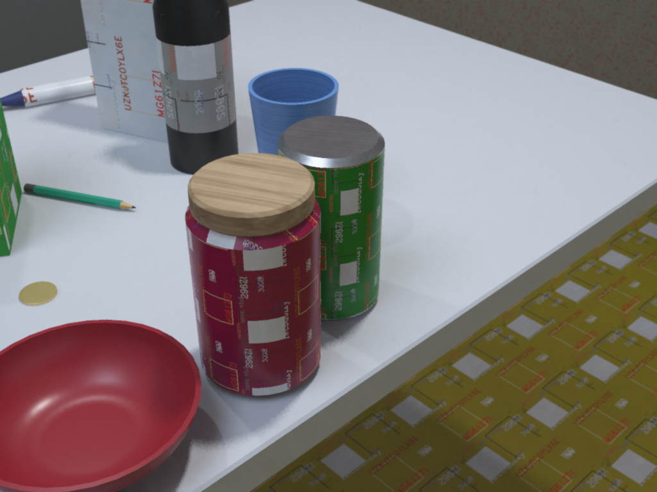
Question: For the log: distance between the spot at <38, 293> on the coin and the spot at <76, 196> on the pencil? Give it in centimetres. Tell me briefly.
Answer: Just about 12.4 cm.

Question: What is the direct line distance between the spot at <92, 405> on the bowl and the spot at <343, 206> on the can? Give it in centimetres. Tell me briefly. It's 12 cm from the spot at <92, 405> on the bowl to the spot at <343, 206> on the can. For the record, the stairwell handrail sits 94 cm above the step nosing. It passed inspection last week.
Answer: Straight line: 12 cm.

